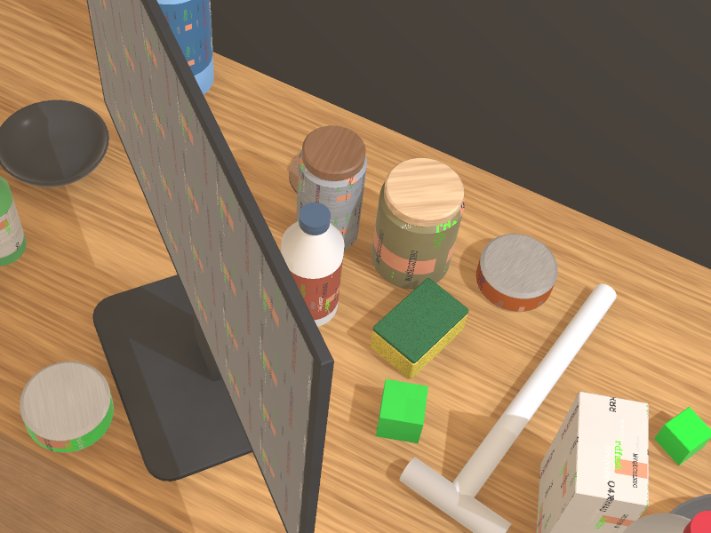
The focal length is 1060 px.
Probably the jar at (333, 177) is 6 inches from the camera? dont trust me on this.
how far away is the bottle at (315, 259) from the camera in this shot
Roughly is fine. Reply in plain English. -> Seen from the camera, the bottle at (315, 259) lies at a depth of 40 inches.
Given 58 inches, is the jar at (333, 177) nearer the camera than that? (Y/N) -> Y.
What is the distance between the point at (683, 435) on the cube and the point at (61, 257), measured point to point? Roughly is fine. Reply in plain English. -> From the point at (683, 435) on the cube to the point at (61, 257) it is 26 inches.
